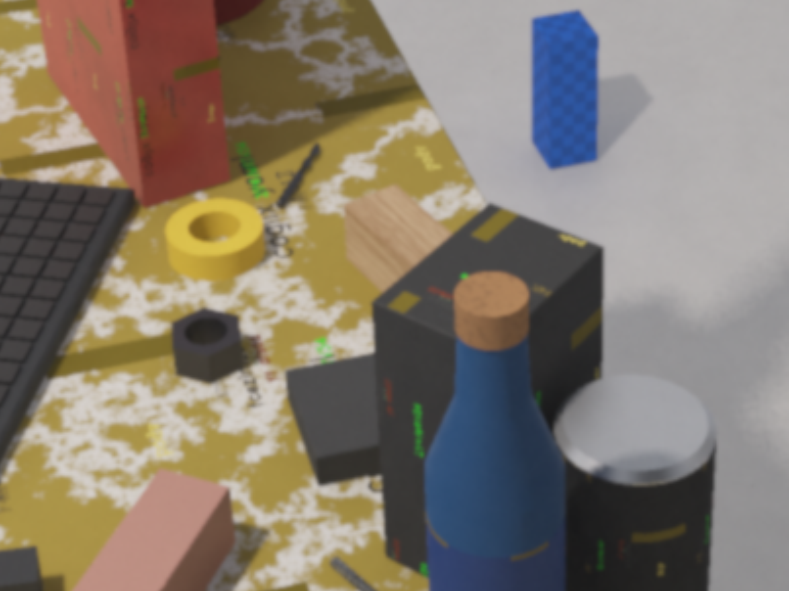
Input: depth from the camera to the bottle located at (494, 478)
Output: about 870mm
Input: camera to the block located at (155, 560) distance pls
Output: about 1001mm
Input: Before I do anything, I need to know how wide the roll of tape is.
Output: about 58mm
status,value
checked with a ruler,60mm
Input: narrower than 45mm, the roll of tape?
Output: nope
